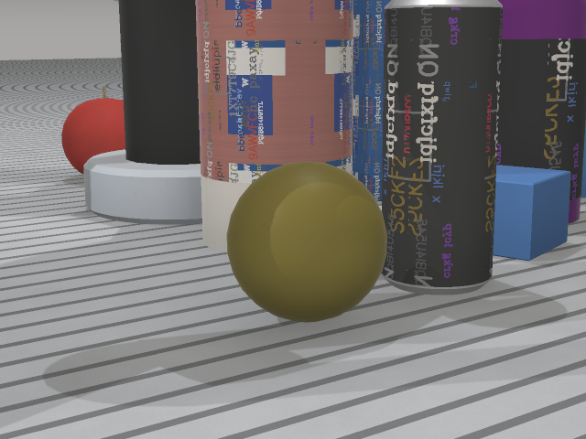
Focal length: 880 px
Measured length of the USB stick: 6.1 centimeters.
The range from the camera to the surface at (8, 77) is 270 centimeters.
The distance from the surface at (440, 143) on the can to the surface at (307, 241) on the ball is 9 centimeters.
